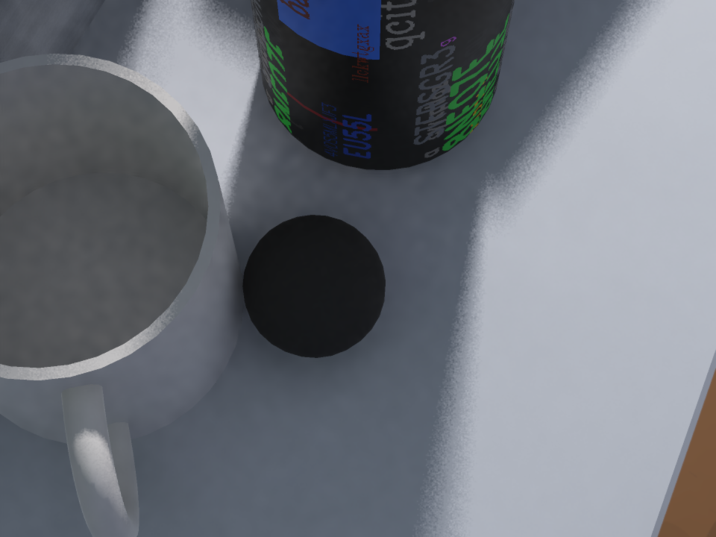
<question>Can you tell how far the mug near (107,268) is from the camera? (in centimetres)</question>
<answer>42.2 cm.</answer>
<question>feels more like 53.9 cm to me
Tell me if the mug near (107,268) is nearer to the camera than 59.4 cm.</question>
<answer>Yes.</answer>
